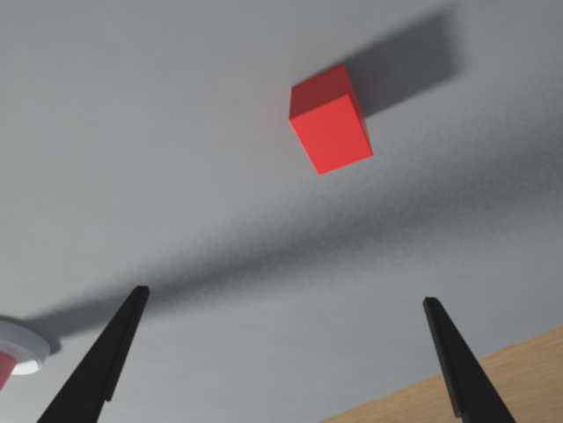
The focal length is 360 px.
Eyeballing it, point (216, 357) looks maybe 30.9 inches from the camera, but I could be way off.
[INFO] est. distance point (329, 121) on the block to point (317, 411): 18.1 inches
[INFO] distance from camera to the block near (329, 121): 6.1 inches
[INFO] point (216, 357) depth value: 15.5 inches
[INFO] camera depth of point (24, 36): 6.8 inches
